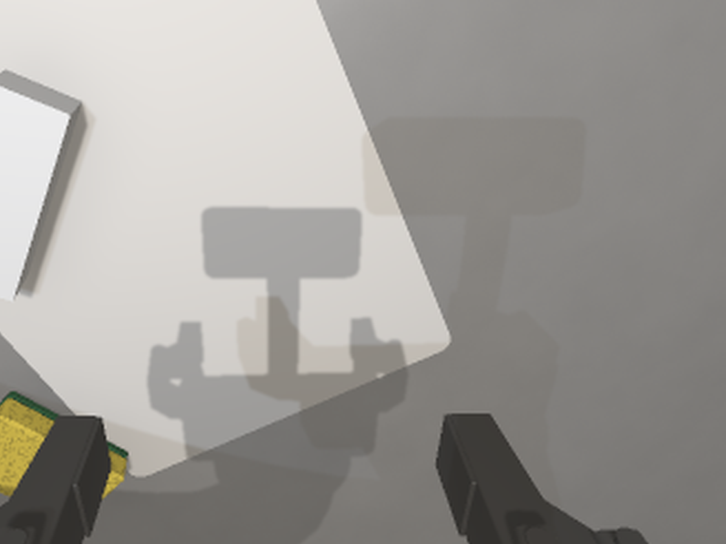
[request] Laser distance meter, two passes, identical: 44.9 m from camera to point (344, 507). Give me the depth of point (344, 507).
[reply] It looks closer to 44.9 centimetres, so I'd double-check that 44.9 m.
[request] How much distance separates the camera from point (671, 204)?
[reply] 37.4 centimetres
